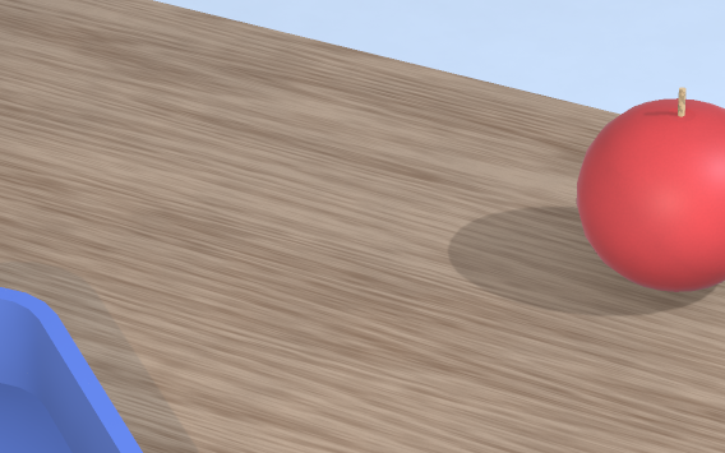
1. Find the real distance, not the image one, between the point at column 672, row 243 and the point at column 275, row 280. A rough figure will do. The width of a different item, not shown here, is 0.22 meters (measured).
It comes to 0.14 meters.
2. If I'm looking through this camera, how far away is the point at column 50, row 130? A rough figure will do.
The point at column 50, row 130 sits about 1.28 meters away.
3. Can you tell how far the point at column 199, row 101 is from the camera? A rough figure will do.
Looks like 1.3 meters.
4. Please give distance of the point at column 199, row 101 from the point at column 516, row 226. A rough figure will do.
They're about 0.15 meters apart.
